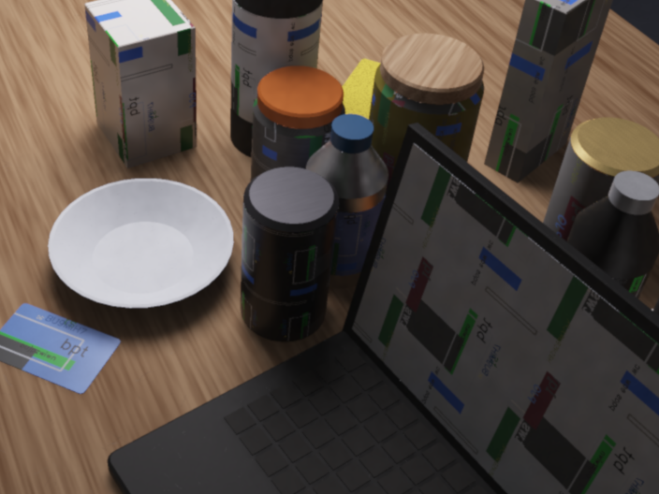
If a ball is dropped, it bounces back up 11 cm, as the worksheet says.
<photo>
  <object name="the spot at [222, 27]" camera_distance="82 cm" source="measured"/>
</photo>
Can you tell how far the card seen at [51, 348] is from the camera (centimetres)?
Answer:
56
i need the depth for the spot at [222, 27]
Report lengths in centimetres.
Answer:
82
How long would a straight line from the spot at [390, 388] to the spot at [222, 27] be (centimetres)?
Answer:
41
